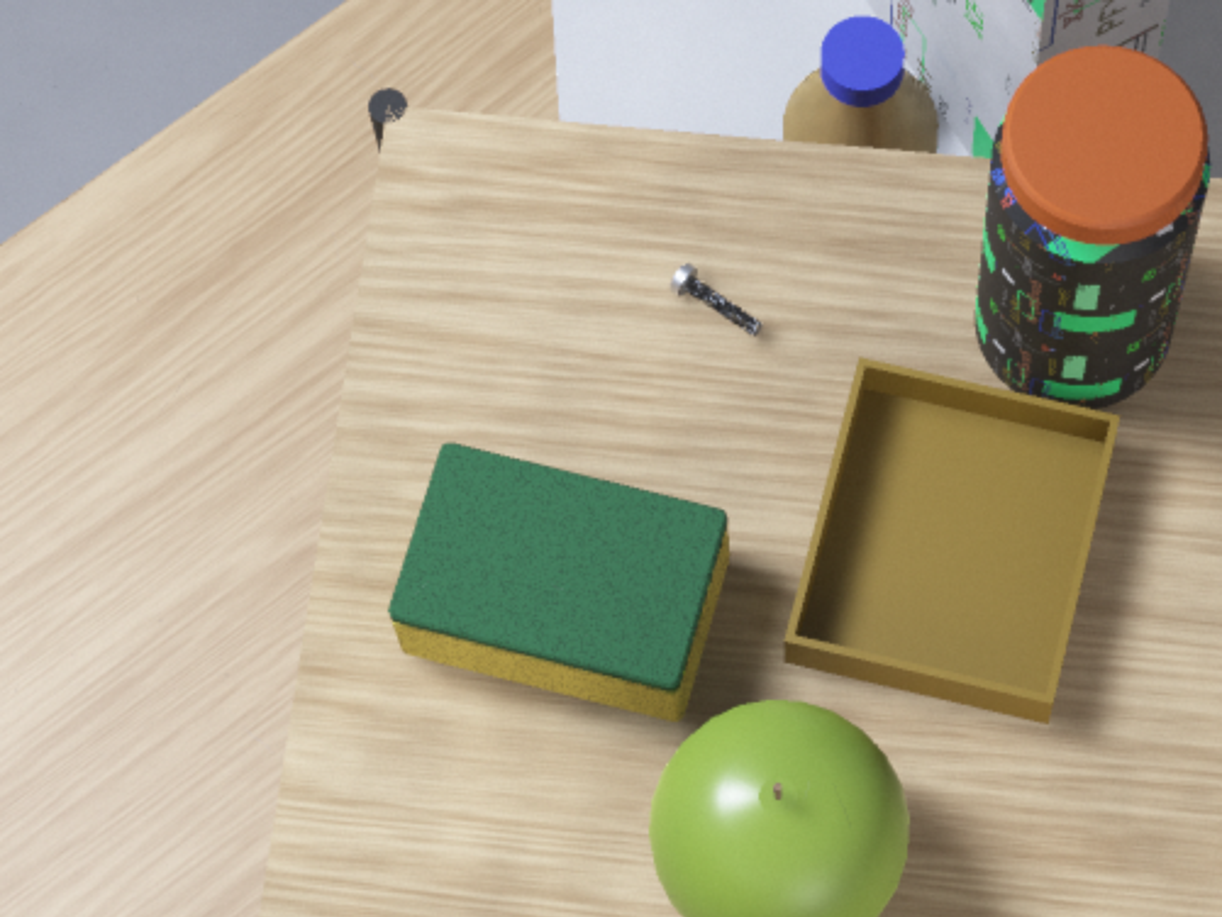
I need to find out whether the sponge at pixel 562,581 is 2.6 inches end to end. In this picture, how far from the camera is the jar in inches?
39.7 inches.
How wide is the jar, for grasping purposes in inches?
2.6 inches.
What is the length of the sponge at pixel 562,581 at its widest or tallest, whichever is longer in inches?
3.9 inches.
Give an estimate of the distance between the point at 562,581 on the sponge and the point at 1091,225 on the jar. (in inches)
8.1 inches.
